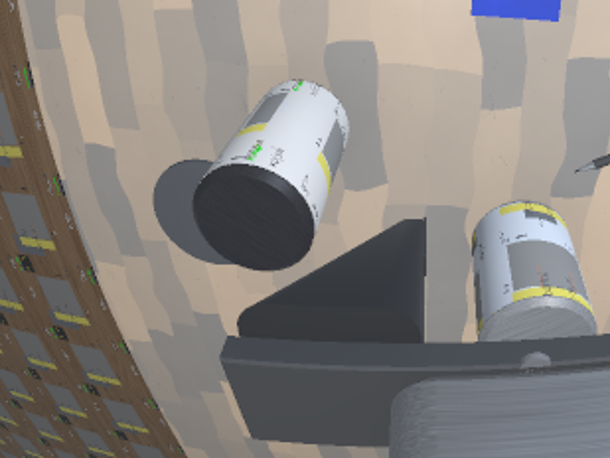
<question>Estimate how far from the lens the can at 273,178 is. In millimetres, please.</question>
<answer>262</answer>
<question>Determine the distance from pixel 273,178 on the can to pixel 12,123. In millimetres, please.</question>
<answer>1669</answer>
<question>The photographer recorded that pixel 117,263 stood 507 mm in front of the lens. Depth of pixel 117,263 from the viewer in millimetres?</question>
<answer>507</answer>
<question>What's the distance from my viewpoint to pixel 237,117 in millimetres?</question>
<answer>385</answer>
